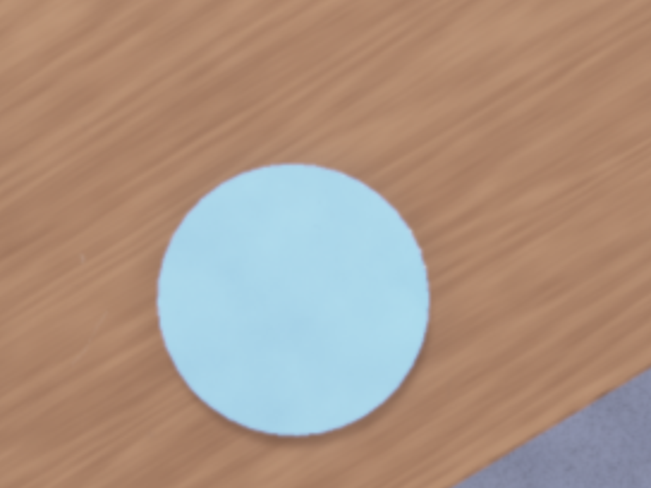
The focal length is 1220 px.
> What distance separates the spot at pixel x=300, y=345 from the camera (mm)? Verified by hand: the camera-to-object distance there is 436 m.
It looks closer to 436 mm, so I'd double-check that 436 m.
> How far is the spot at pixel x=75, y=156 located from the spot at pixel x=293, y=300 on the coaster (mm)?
93 mm
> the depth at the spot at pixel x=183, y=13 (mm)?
439 mm
